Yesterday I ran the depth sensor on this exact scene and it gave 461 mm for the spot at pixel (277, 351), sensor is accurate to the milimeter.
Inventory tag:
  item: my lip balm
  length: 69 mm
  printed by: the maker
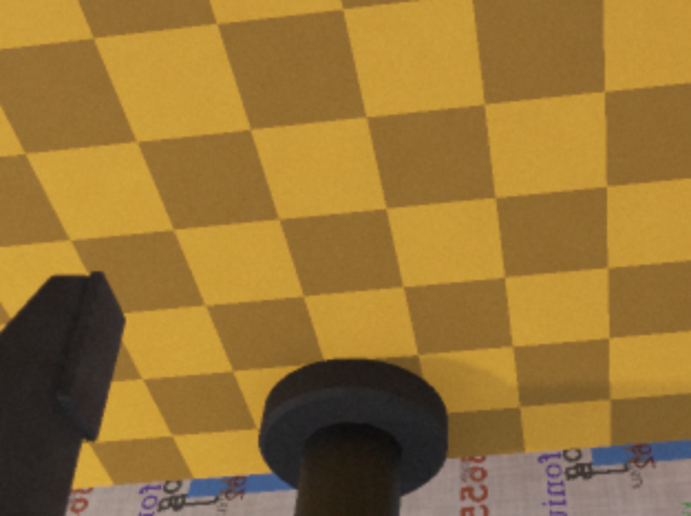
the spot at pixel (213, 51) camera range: 350 mm
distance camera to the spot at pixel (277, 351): 461 mm
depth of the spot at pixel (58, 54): 357 mm
